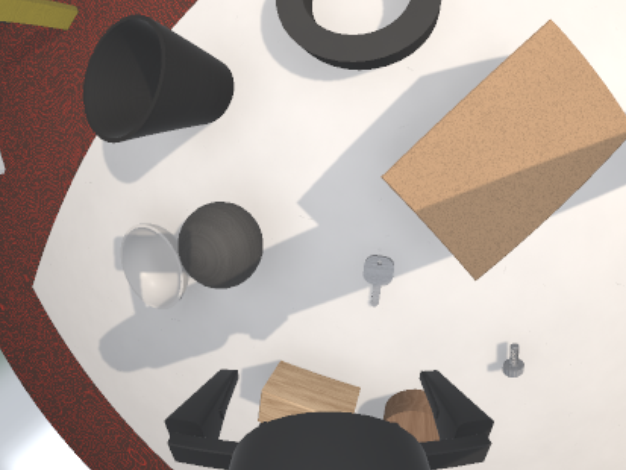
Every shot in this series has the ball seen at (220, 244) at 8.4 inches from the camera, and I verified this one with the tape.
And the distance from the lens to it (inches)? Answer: 8.4
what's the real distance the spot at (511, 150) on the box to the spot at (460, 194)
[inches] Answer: 1.4
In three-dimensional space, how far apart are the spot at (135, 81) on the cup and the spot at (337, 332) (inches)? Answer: 10.5
